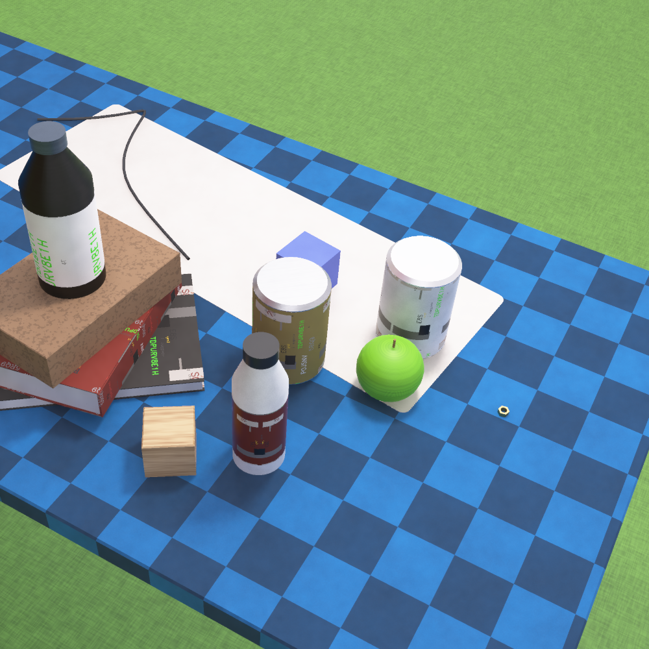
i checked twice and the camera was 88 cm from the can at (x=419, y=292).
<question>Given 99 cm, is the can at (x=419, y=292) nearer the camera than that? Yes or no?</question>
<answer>yes</answer>
